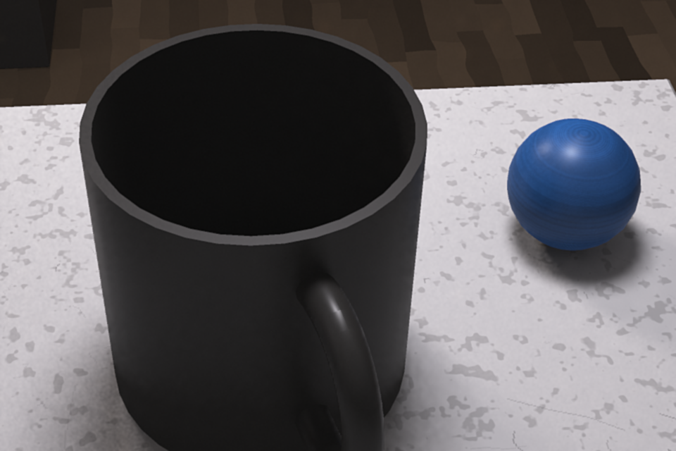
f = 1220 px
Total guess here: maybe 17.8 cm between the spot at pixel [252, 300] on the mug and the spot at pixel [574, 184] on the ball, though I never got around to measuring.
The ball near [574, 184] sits 37.7 cm from the camera.
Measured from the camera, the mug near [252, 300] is 29 cm away.
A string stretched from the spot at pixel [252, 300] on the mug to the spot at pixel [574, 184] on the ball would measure 13.1 cm.
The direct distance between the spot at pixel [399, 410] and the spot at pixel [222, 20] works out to 170.4 cm.
